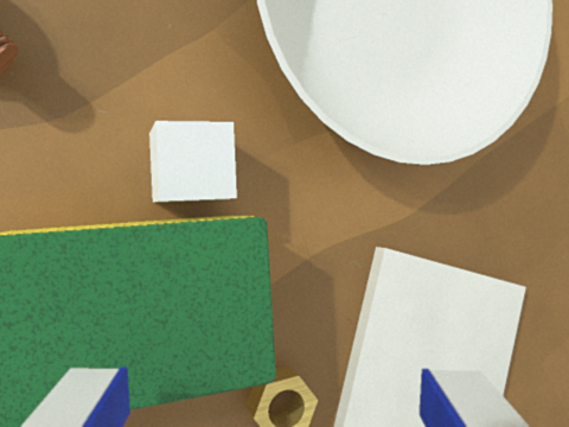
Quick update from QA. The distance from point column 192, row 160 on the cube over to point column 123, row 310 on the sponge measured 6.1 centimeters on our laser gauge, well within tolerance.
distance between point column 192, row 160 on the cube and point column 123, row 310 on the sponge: 6.1 centimeters.
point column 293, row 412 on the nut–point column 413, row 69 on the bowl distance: 18.2 centimeters.
